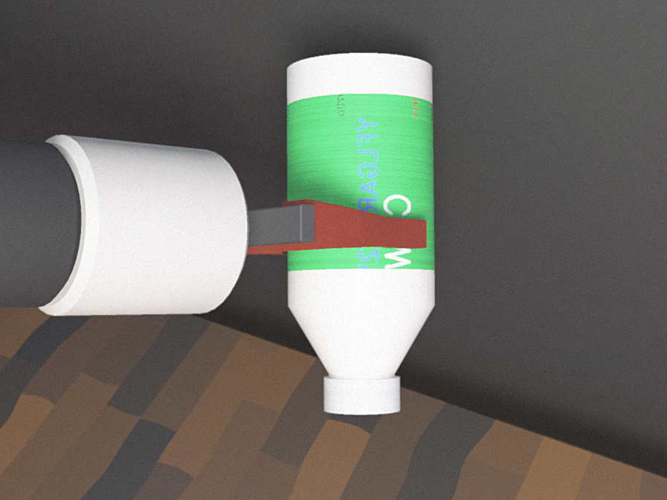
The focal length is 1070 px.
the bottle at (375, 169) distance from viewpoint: 0.398 m.
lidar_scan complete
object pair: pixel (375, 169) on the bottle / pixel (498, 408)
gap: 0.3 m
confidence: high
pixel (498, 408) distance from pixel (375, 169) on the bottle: 0.3 m.
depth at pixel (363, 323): 0.366 m.
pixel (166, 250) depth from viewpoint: 0.306 m.
